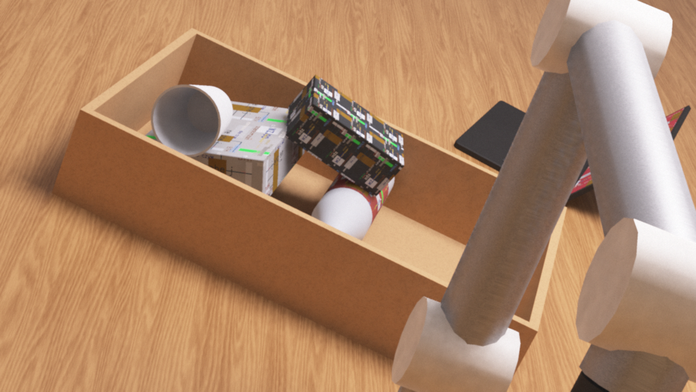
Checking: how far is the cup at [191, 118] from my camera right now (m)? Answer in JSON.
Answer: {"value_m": 1.79}
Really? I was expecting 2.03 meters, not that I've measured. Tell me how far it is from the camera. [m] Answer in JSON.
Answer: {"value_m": 1.79}
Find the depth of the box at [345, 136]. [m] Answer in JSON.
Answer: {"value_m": 1.8}
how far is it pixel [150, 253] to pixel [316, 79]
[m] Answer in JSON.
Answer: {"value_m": 0.35}
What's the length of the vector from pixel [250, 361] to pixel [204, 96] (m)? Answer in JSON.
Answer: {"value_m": 0.41}
